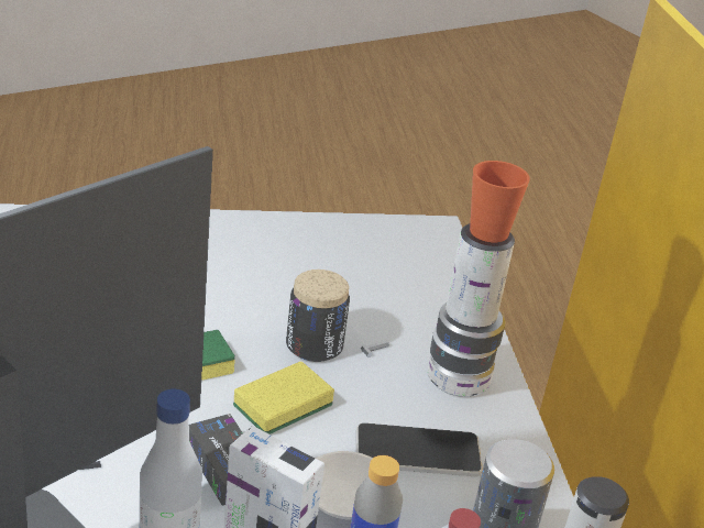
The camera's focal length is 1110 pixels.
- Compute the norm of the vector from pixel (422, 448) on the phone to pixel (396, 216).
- 56 centimetres.
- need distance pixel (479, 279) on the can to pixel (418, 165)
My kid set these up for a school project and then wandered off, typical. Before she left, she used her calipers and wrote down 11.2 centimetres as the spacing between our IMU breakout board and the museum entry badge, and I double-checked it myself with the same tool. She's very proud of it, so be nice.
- 242 centimetres.
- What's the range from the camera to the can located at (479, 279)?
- 134 centimetres.
